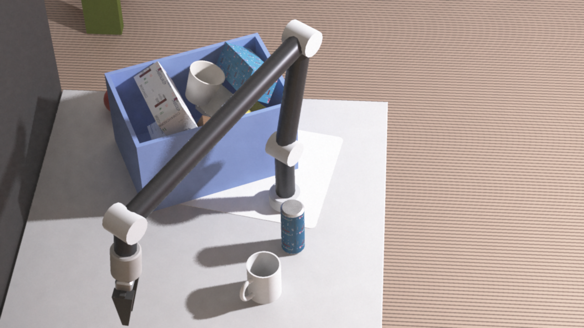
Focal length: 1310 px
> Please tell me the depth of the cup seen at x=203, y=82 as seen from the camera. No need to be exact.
3m
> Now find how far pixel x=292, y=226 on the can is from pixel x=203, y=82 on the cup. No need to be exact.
0.4m
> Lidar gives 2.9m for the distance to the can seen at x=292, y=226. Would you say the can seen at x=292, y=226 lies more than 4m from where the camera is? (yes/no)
no
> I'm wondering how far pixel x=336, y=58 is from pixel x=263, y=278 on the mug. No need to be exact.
1.7m
